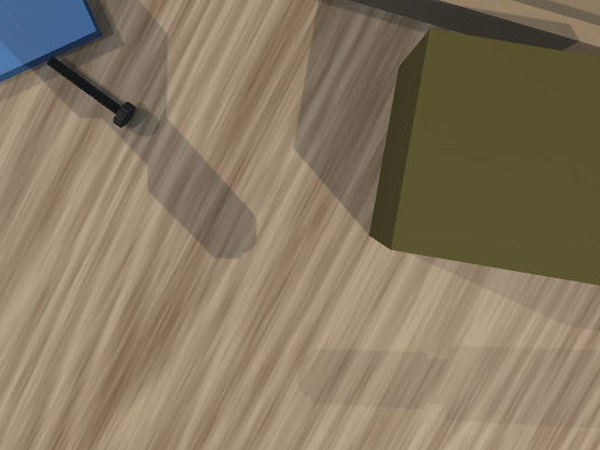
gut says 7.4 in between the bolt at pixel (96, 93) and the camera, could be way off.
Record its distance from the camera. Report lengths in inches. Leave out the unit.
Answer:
7.8
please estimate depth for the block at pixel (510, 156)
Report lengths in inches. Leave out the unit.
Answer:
6.1
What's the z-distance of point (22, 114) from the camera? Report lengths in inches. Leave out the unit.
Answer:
8
